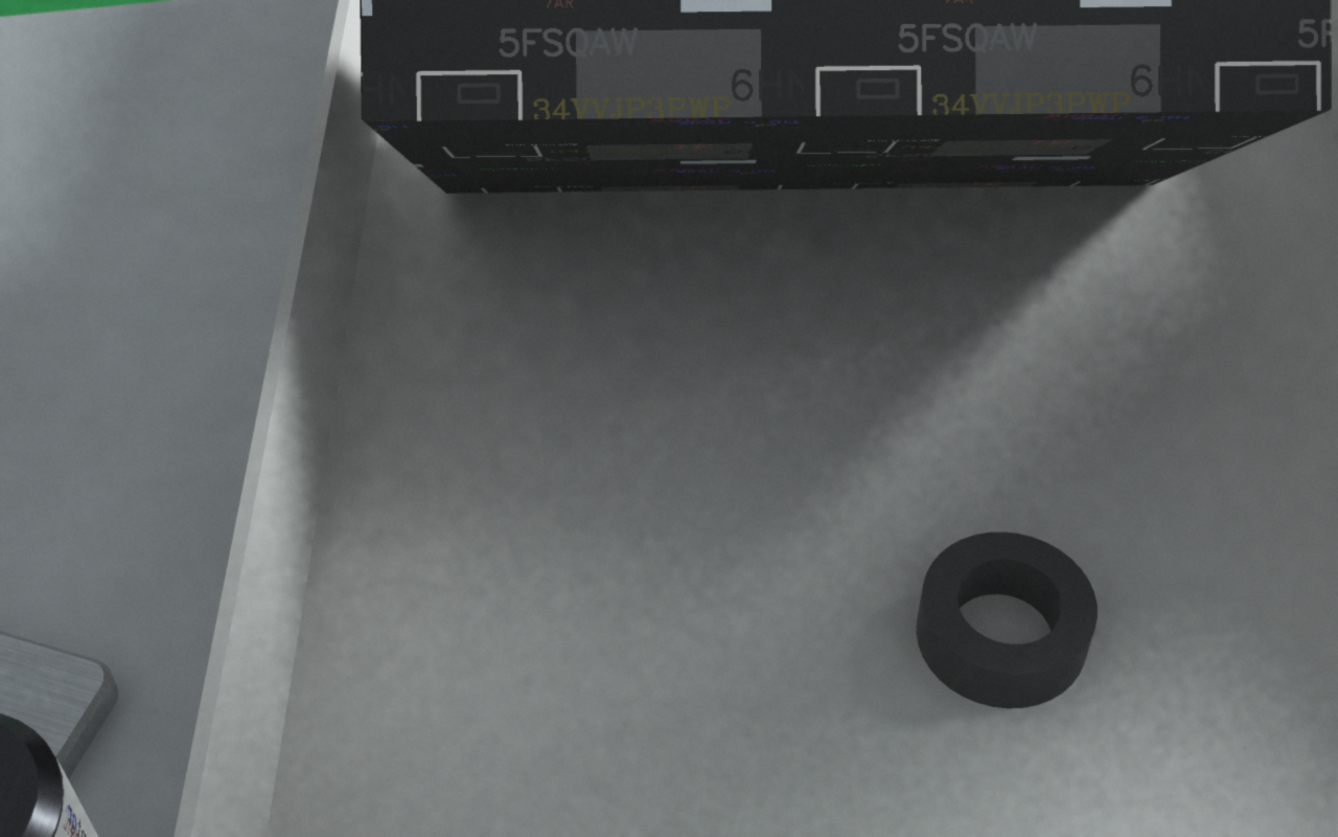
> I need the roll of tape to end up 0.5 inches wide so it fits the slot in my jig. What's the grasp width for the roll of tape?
2.1 inches.
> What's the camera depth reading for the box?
20 inches.
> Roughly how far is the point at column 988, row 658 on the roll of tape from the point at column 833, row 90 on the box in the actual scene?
6.9 inches.
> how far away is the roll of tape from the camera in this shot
20.7 inches.
